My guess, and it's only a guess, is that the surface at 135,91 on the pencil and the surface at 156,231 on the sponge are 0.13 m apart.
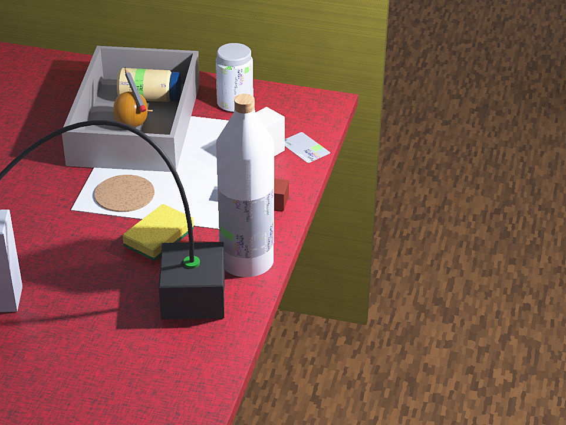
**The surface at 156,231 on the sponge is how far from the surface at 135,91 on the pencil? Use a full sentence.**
The segment joining the surface at 135,91 on the pencil and the surface at 156,231 on the sponge has a length of 0.35 m.

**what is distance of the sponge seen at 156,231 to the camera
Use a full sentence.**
Relative to the camera, the sponge seen at 156,231 sits at a depth of 1.98 m.

